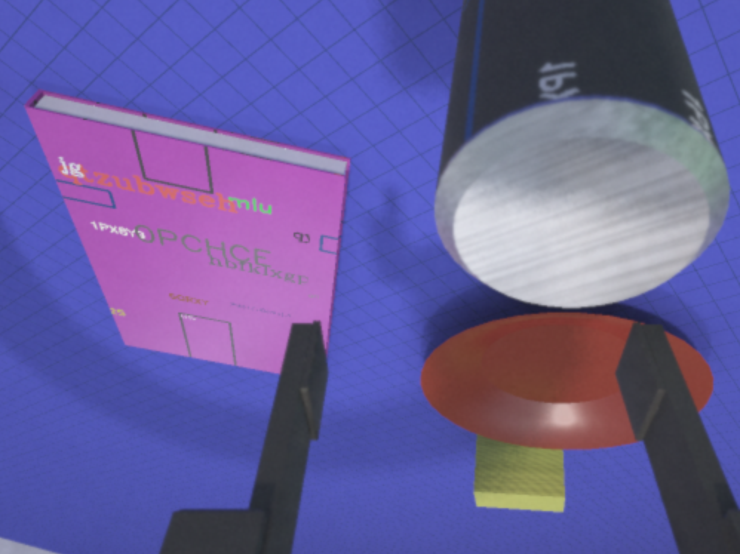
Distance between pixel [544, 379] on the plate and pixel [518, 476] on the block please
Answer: My estimate is 4 in.
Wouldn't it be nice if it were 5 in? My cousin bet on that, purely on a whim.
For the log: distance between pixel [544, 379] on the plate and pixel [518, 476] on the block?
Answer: About 4 in, straight-line.
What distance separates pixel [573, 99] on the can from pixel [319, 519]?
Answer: It's about 30.8 in.
